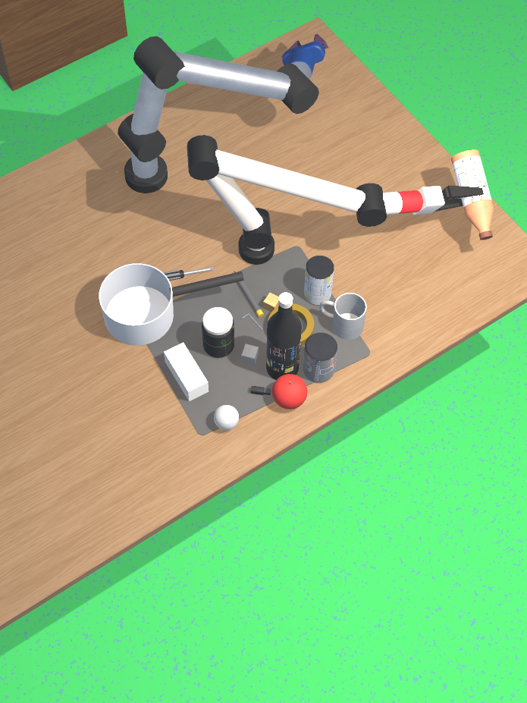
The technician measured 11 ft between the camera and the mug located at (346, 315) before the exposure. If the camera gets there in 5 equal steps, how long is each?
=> That would be 2.2 ft.
